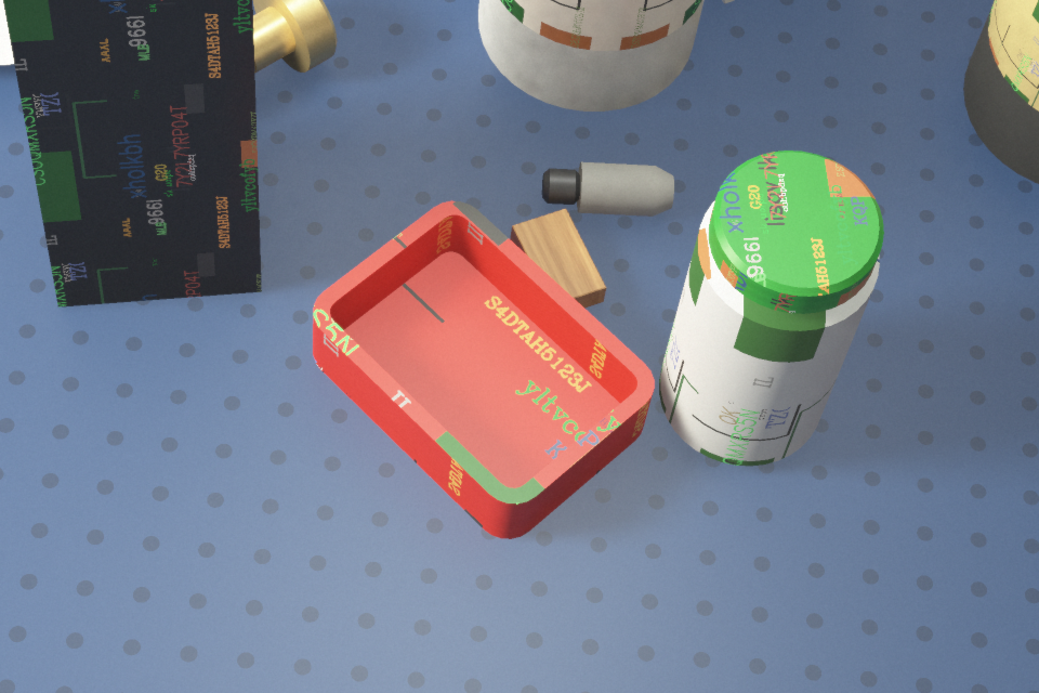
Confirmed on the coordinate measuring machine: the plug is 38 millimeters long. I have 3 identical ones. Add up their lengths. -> 114 millimeters
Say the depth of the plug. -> 679 millimeters
